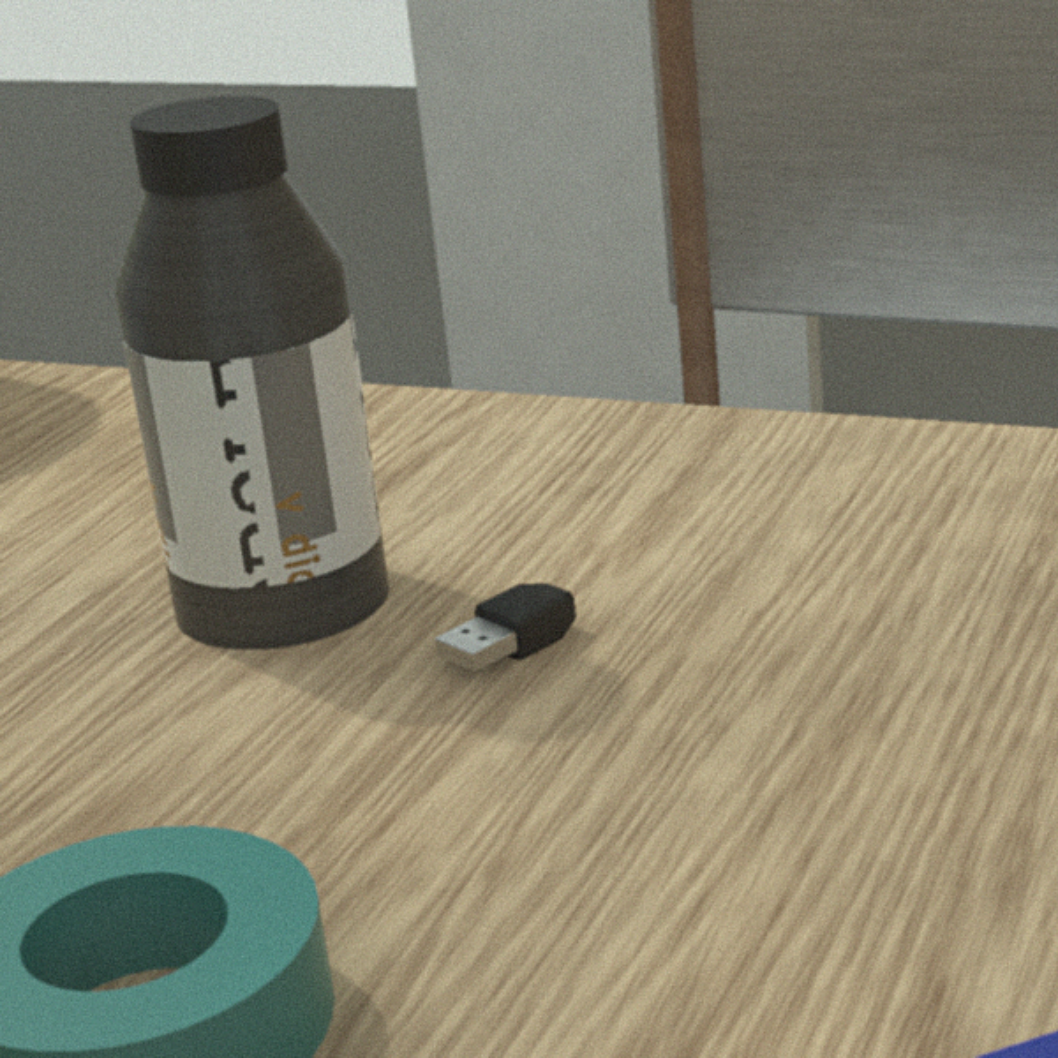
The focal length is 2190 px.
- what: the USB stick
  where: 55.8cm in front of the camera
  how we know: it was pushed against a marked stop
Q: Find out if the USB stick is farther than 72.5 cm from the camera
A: No.
